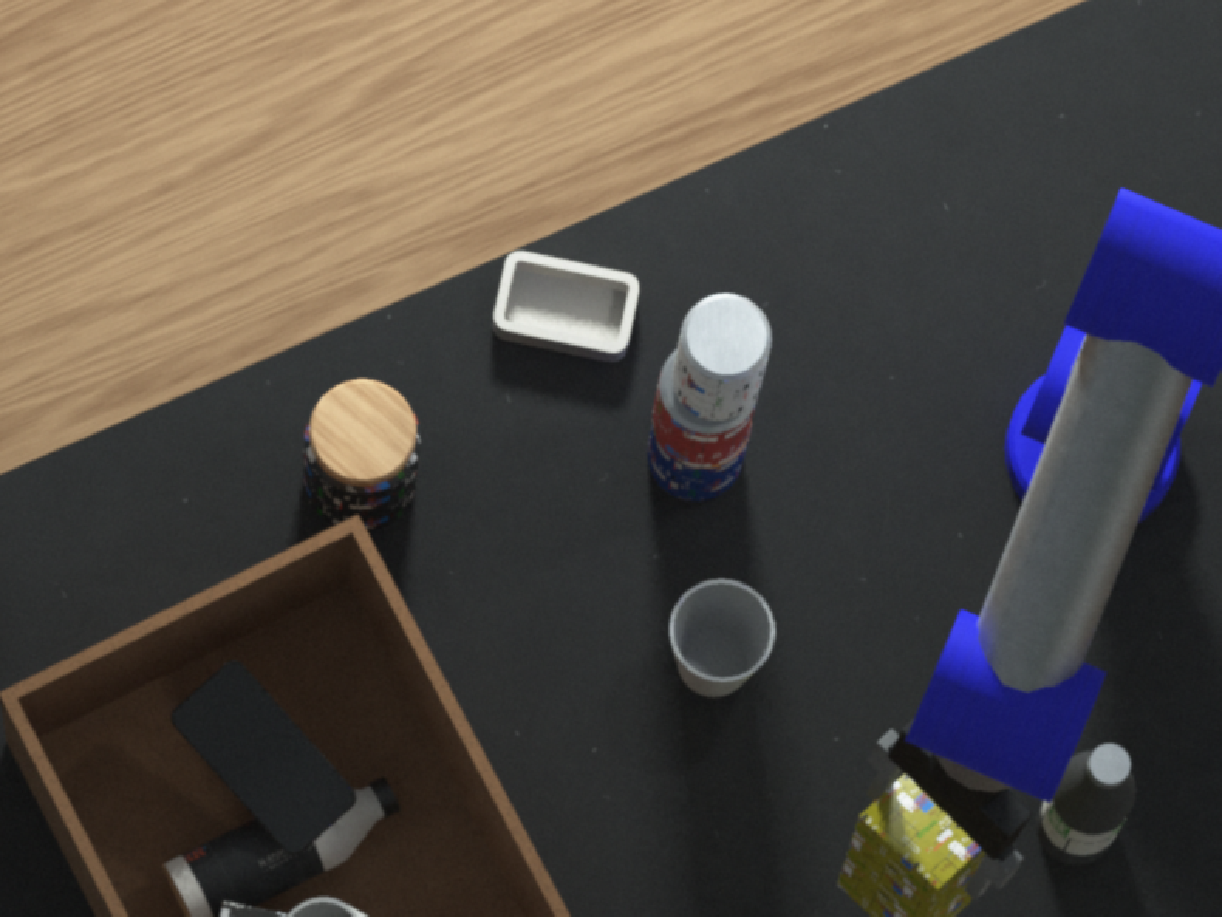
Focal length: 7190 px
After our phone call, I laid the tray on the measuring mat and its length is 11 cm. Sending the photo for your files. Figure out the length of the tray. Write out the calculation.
True size = 11.0 cm, as given
So the length is 11.0 cm.
